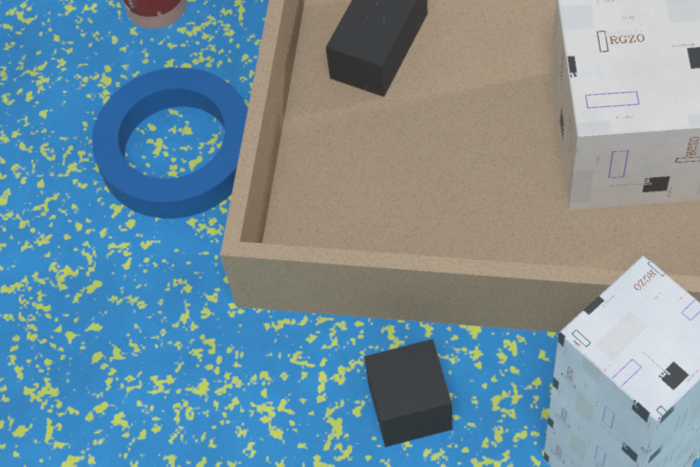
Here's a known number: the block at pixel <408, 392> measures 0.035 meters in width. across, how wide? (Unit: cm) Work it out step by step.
Real size = 3.5 cm (your figure)
Answer: 3.5 cm
